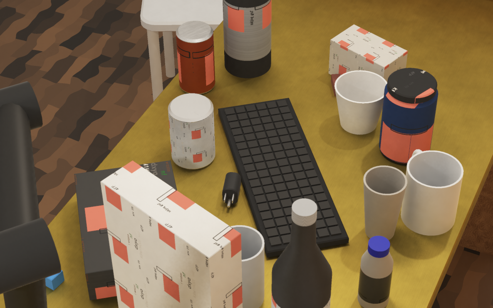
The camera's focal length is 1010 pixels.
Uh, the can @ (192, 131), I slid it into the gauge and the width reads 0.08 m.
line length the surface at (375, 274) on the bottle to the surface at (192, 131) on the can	0.45 m
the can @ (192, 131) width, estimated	0.08 m
